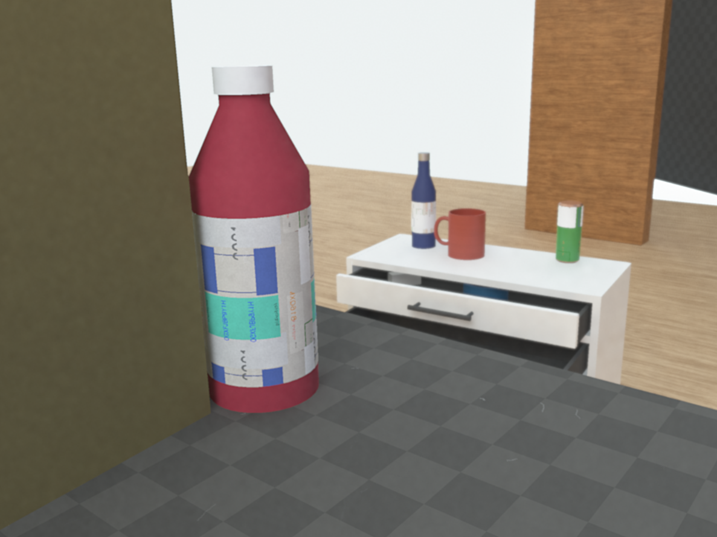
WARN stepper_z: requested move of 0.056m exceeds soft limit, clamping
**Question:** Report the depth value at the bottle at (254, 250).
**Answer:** 0.344m

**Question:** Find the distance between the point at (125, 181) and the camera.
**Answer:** 0.306m

